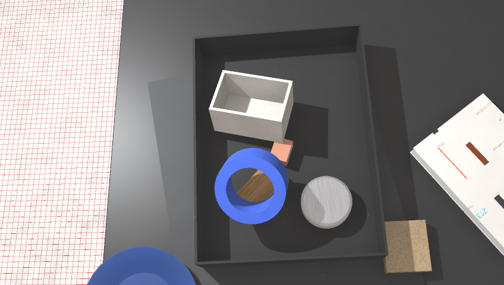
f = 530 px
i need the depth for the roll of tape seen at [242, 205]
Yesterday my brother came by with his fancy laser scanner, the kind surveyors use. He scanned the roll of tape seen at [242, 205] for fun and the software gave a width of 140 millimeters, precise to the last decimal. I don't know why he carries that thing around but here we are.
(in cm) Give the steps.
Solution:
True size = 14.0 cm (as stated)
Edge pixels: (220, 170), (283, 201)
Size in the image = √((283 − 220)² + (201 − 170)²) = 70 px
Depth = focal length × true size / size in the image = 530 × 14.0 / 70 = 106.0 cm
